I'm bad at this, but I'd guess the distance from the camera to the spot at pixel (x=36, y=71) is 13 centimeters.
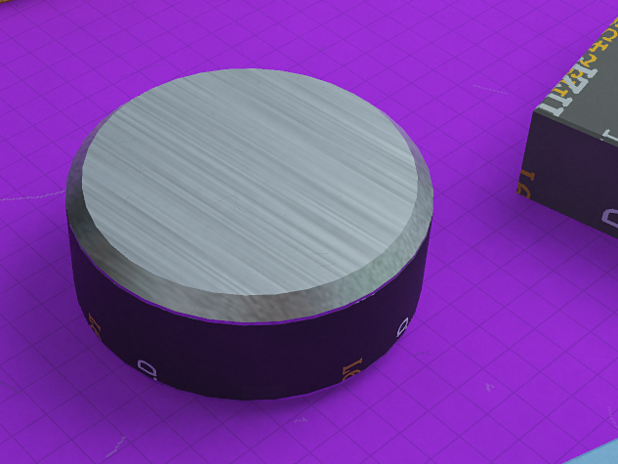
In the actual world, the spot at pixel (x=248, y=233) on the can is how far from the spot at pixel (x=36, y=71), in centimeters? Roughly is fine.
~12 centimeters
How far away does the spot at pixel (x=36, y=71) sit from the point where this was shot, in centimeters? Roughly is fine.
~39 centimeters
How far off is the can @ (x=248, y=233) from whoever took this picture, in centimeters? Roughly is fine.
~30 centimeters
